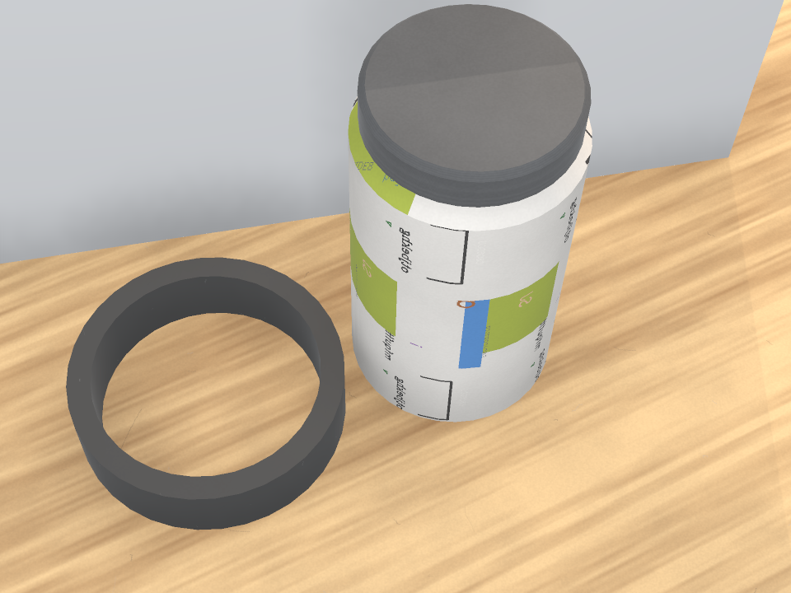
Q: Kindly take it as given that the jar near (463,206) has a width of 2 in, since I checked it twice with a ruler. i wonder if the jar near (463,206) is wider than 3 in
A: No.
